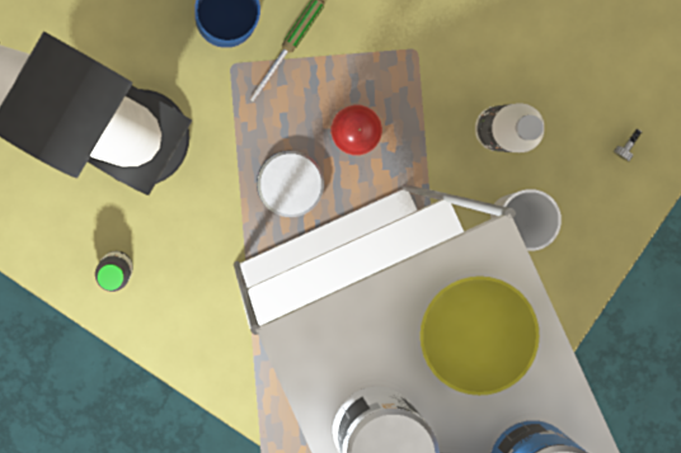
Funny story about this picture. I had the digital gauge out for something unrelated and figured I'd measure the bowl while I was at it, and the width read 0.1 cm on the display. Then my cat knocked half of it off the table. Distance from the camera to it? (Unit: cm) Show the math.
0.1 cm can't be right, so I'll go by the picture.
Real size: about 10.0 cm
Edges: (437, 293), (522, 378)
Size in the image = sqrt((522 - 437)^2 + (378 - 293)^2) = 120 px
Focal length: about 1460 px
Distance from the camera = focal length * real size / size in the image = 1460 * 10.0 / 120 = 121.7 cm
